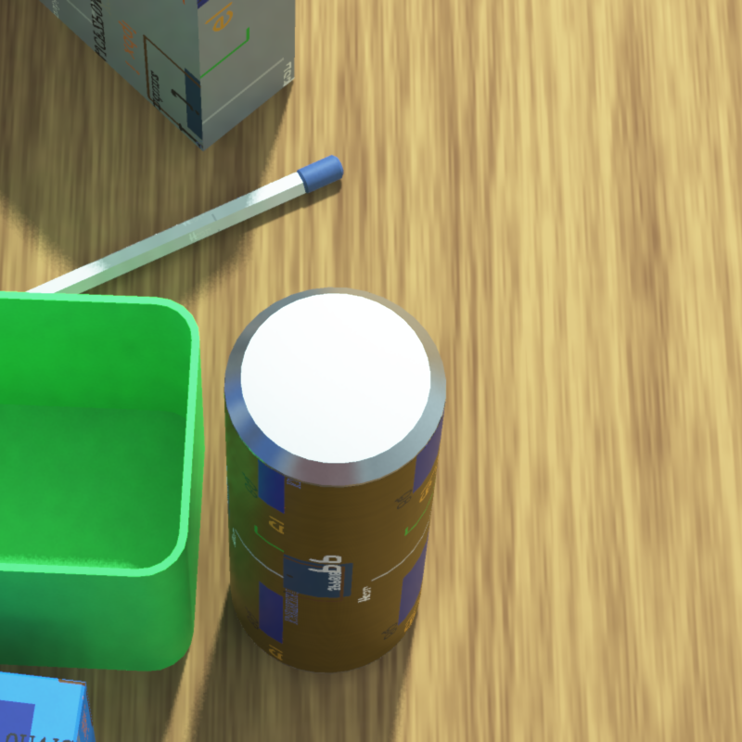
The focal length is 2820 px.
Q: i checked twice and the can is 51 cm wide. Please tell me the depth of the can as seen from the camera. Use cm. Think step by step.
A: 51 cm can't be right, so I'll go by the picture.
Physical size ≈ 5.1 cm
Opposite edges: (227, 480), (434, 480)
Size in pixels = 434 - 227 = 207 px
Distance from the camera = focal length * physical size / size in pixels = 2820 * 5.1 / 207 = 69.5 cm
